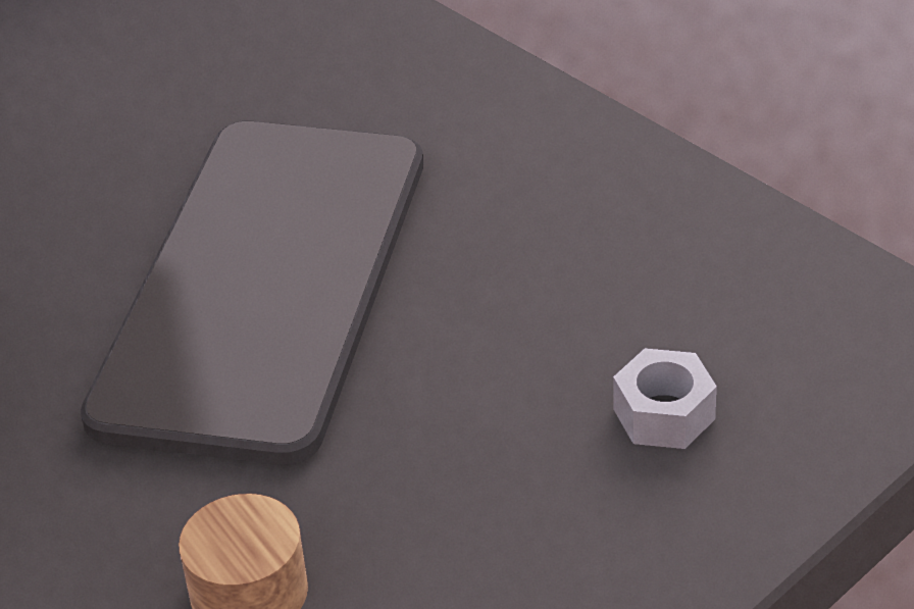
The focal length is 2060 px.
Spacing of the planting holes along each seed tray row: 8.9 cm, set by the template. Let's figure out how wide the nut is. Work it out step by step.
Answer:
Distance ≈ 58.5 cm
Edges: (615, 394), (715, 403)
Size in the image = √((715 − 615)² + (403 − 394)²) = 100 px
True size = distance × size in the image ÷ focal length = 58.5 × 100 ÷ 2060 = 2.8 cm
